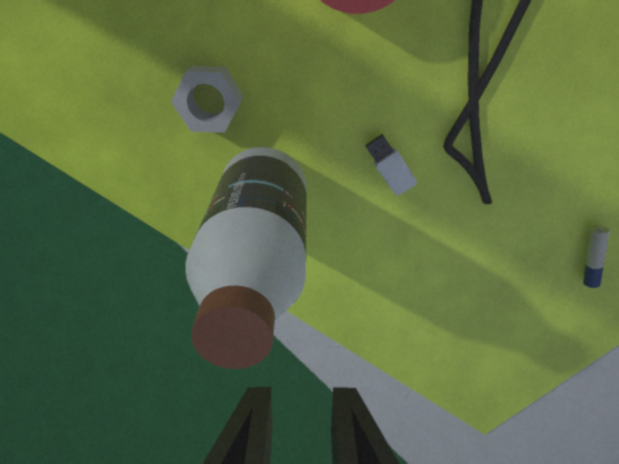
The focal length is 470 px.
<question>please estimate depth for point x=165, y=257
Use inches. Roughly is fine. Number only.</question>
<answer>34</answer>
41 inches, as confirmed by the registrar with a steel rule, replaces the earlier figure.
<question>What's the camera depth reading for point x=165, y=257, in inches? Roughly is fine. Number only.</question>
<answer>41</answer>
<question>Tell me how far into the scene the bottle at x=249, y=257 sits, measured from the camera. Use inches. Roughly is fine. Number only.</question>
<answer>9</answer>
